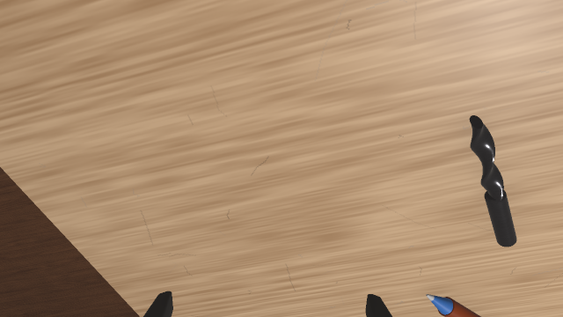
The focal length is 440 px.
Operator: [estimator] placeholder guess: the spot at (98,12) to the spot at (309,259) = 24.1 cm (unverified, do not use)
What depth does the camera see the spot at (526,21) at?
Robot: around 13.9 cm
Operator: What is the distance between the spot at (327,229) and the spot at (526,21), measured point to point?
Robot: around 11.6 cm
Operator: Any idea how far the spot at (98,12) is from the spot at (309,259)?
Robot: around 14.6 cm
